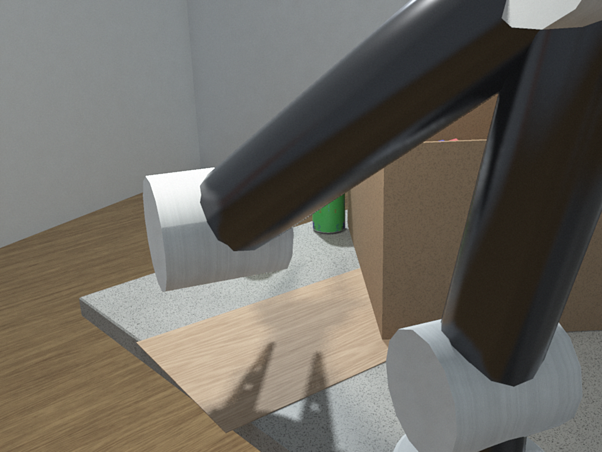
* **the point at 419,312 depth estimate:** 71.9 cm
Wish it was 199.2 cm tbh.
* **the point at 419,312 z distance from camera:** 71.9 cm
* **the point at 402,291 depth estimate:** 71 cm
